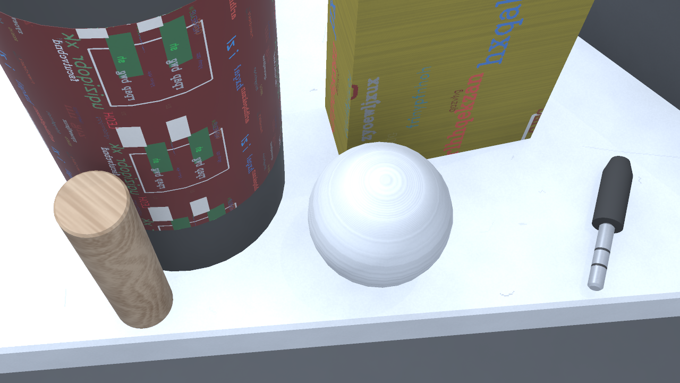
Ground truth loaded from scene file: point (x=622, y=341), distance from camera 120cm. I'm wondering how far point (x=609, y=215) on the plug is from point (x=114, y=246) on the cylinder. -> 20.2cm
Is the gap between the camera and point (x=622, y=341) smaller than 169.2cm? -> Yep
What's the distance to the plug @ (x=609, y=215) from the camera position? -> 33.3cm
